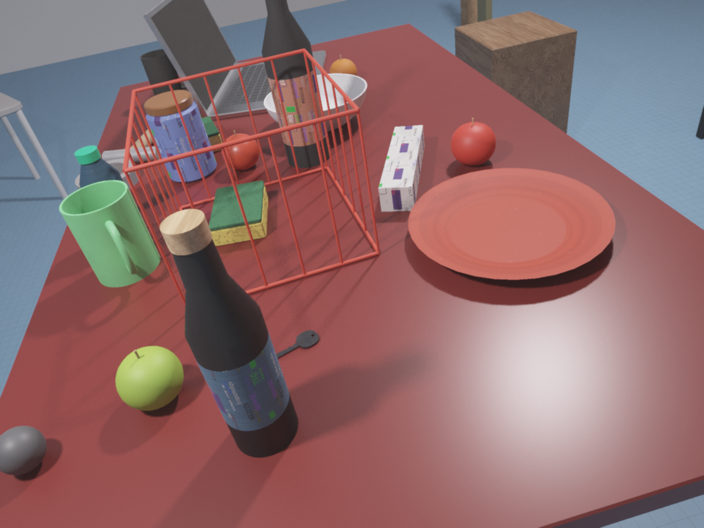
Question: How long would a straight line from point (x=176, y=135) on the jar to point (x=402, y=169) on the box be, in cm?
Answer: roughly 37.5 centimetres

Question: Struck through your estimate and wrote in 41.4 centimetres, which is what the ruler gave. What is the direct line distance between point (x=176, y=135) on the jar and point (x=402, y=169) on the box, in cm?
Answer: 41.4 centimetres

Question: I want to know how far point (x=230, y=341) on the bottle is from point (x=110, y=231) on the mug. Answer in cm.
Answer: roughly 36.9 centimetres

